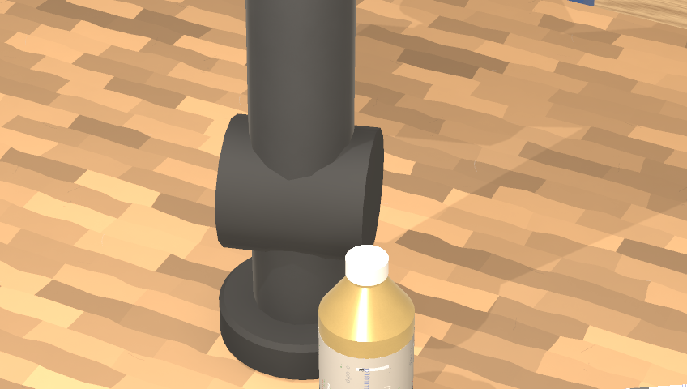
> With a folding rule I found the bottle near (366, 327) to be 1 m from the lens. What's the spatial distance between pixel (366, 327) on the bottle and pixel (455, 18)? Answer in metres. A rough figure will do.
0.5 m
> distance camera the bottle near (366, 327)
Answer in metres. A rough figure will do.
1 m
